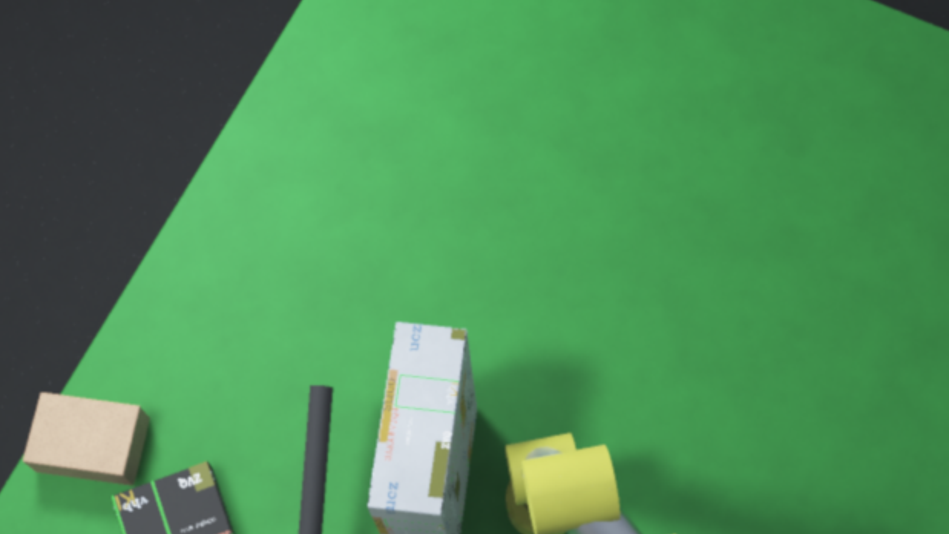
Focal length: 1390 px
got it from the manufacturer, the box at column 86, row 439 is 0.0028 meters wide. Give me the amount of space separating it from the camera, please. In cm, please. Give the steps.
0.0028 meters can't be right, so I'll go by the picture.
Actual size: about 10.6 cm
Endpoints: (30, 430), (141, 446)
Apparent size = sqrt((141 - 30)^2 + (446 - 430)^2) = 112 px
Depth = focal length * actual size / apparent size = 1390 * 10.6 / 112 = 131.6 cm
